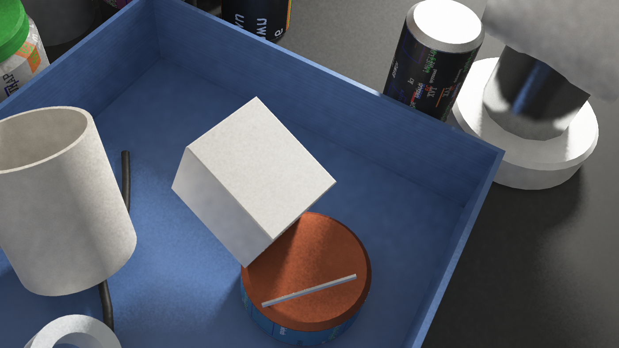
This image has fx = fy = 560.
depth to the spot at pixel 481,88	48 centimeters
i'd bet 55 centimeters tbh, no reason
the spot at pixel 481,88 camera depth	48 centimeters
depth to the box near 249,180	31 centimeters
